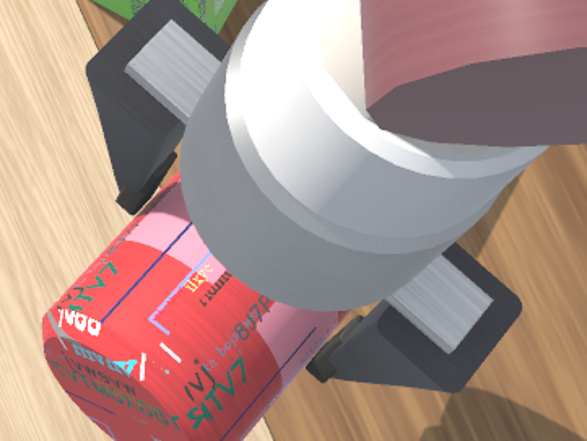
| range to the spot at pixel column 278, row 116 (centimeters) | 44 |
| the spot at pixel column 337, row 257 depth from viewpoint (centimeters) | 47 |
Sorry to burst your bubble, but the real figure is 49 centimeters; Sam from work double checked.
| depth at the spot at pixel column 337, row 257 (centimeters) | 49 |
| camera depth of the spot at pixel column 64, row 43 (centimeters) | 171 |
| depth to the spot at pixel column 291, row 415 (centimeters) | 81 |
